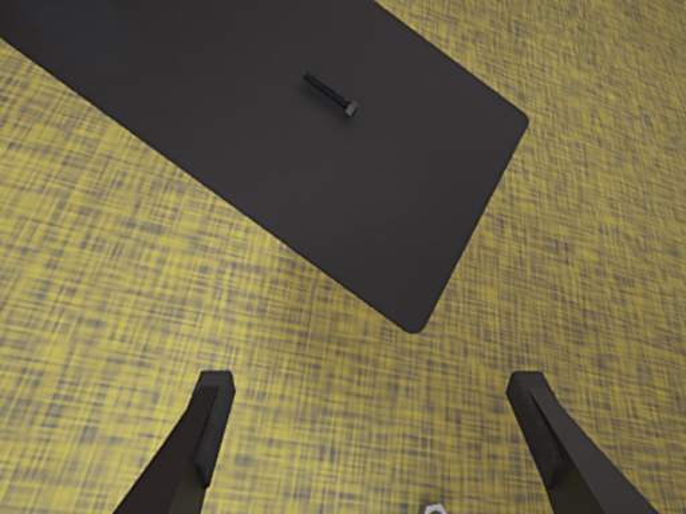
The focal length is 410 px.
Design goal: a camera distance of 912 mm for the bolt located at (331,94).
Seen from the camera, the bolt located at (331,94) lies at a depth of 269 mm.
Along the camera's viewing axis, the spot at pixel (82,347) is 178 mm out.
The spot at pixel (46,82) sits 220 mm from the camera.
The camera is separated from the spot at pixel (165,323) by 192 mm.
